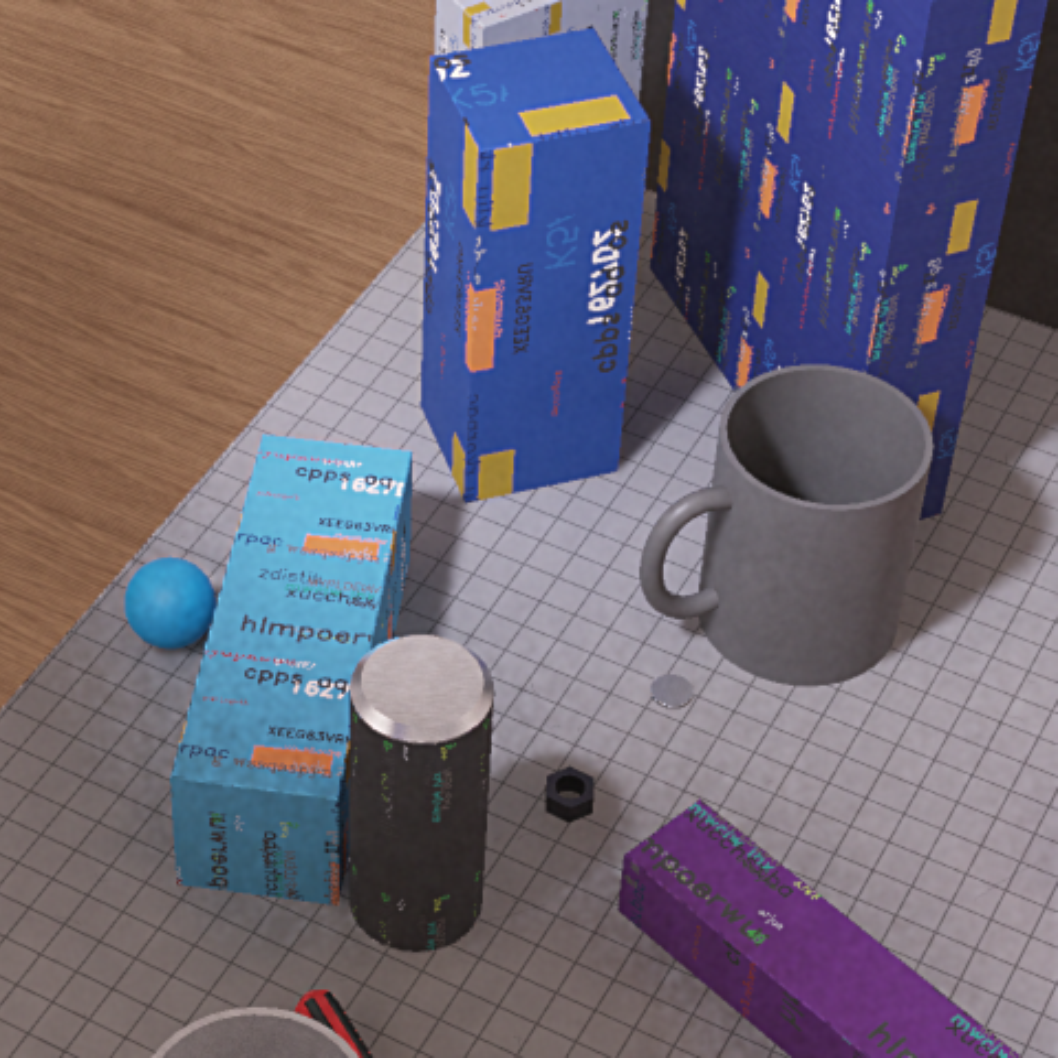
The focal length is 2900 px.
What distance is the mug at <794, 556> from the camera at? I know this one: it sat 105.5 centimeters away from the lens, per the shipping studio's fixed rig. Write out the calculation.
Distance = 105.5 cm (given)
There's nothing to calculate: the depth is 105.5 cm.
